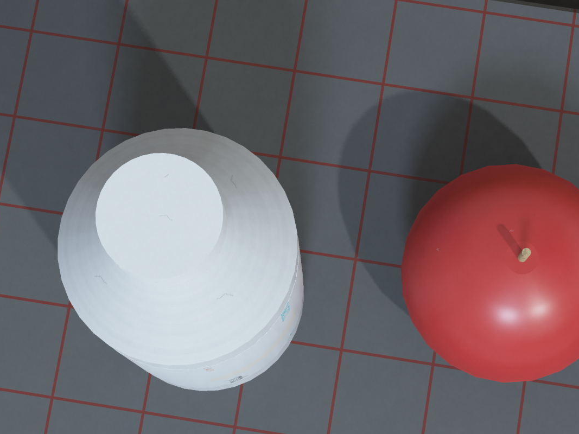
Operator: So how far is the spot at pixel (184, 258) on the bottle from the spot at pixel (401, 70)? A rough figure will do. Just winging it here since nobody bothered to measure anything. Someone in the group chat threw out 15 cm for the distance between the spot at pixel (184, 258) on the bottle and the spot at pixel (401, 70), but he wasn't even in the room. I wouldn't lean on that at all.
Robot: 18 cm.
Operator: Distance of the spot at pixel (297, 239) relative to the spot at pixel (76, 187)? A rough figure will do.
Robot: 6 cm.
